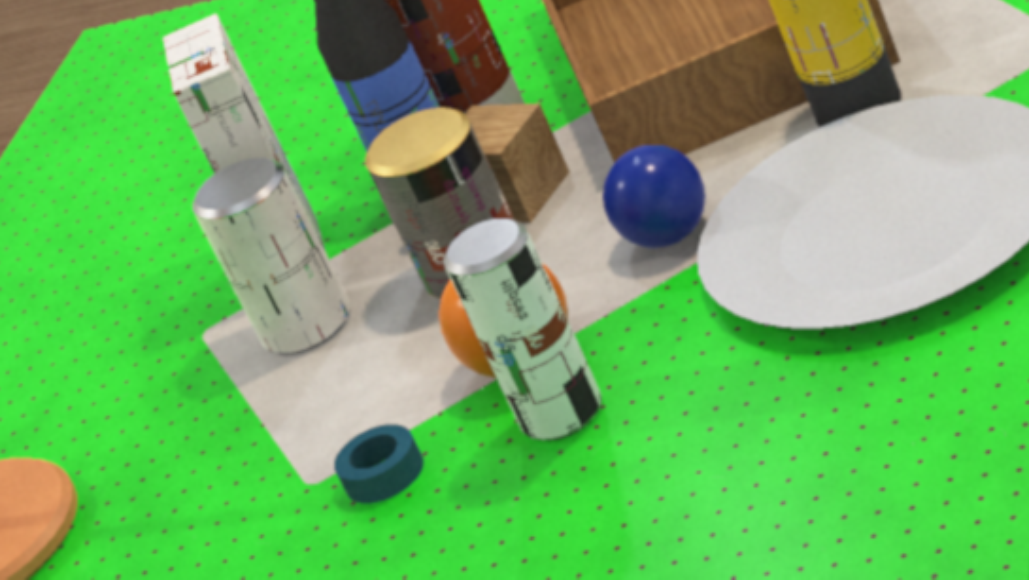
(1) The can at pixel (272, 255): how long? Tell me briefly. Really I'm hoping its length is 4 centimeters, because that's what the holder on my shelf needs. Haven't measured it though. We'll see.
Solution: 13 centimeters or so.
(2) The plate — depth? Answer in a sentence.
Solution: The camera is 180 centimeters from the plate.
